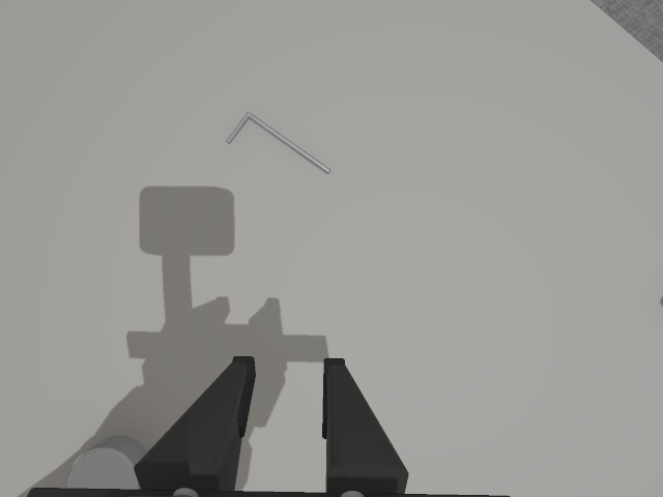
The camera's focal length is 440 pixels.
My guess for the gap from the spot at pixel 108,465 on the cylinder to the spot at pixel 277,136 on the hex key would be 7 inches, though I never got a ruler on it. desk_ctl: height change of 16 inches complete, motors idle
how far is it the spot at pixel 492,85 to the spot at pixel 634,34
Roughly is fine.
roughly 20 inches
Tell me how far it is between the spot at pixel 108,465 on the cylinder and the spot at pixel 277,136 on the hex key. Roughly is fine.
Around 8 inches.
